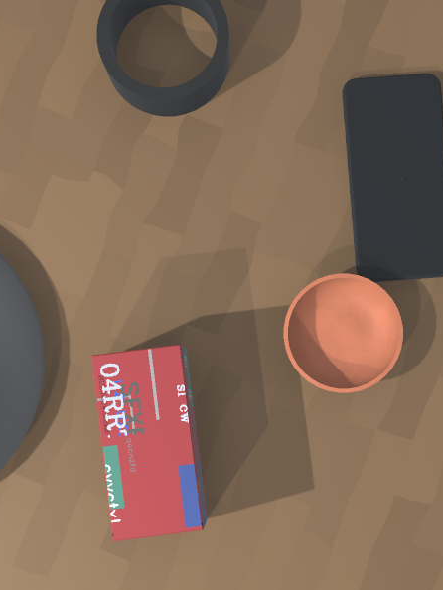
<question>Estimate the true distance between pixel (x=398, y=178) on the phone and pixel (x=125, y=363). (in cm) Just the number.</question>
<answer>24.4</answer>
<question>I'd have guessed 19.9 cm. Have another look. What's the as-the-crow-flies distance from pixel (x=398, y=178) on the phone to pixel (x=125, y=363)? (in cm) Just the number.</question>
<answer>24.4</answer>
